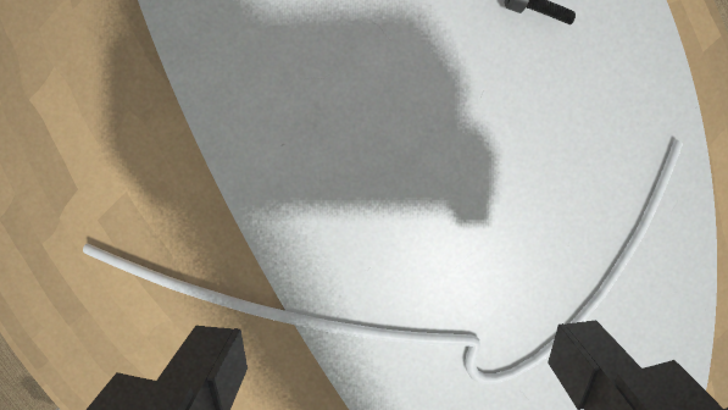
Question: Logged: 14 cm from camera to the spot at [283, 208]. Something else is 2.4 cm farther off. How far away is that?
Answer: 16.4 cm

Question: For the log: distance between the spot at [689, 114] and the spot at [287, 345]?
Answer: 22 cm

